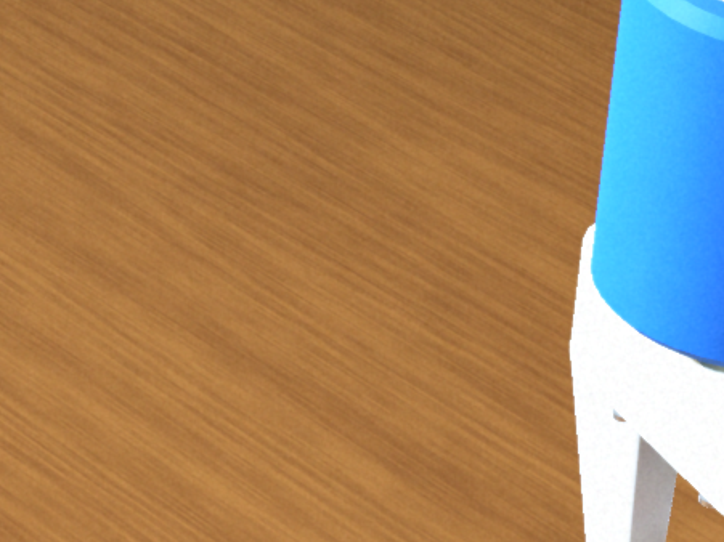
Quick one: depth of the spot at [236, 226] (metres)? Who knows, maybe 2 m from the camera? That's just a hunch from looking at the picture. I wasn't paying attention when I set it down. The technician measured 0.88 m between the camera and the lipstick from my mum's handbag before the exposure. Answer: 2.736
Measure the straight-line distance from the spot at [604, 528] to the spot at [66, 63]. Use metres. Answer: 1.939
